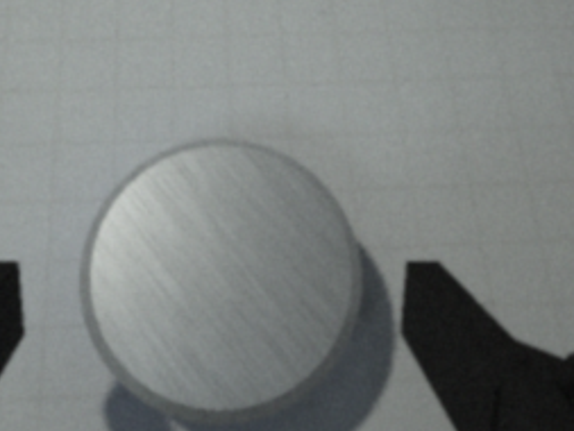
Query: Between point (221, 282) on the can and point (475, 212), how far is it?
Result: It comes to 105 mm.
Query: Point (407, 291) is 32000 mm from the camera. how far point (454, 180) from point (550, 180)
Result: roughly 36 mm
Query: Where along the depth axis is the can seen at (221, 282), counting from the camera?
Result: I'd estimate 176 mm.
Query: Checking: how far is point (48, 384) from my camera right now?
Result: Estimated at 197 mm.
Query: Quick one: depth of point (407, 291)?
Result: Roughly 162 mm. The 32000 mm figure must have the wrong number or unit.
